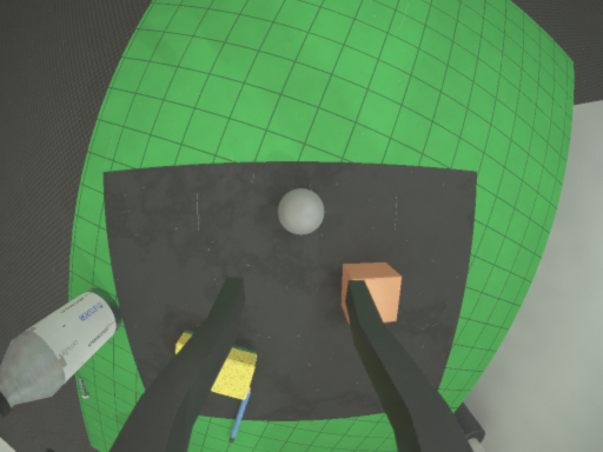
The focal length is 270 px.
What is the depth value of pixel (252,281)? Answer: 26 centimetres.
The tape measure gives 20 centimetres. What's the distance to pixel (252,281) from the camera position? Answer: 20 centimetres.
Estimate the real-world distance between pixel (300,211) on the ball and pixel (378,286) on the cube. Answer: 7 centimetres.
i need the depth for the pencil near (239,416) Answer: 22 centimetres.
